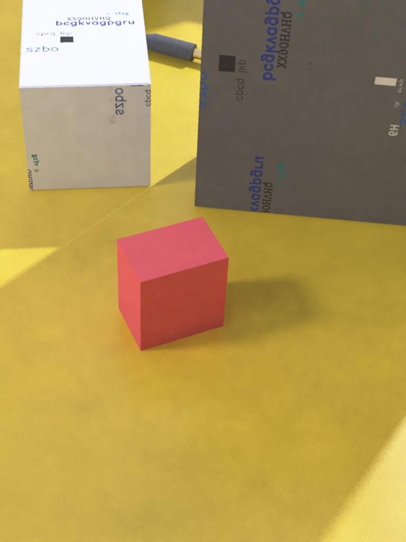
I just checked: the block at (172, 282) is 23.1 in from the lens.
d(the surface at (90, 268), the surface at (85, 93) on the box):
4.5 in
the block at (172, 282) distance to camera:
23.1 in
